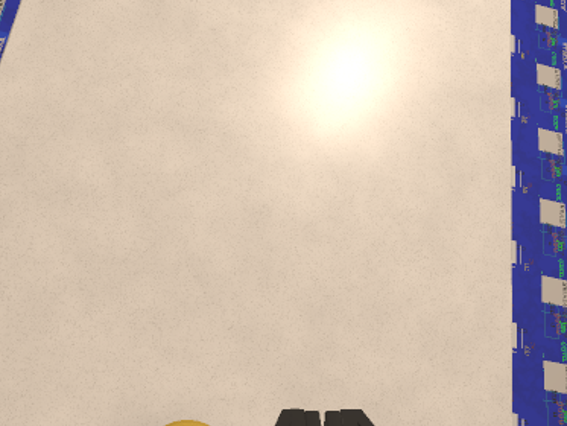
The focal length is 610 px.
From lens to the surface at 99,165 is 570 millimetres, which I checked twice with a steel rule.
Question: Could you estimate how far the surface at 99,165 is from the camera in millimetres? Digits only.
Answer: 570

